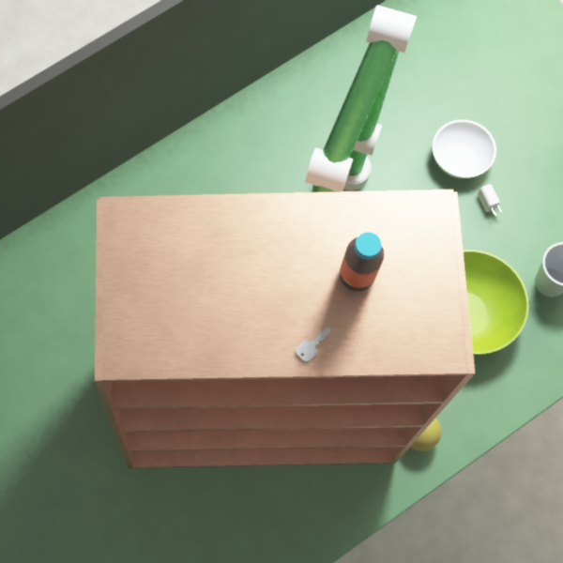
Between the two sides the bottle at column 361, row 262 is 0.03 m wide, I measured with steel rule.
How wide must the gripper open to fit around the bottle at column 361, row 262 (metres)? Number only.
0.03
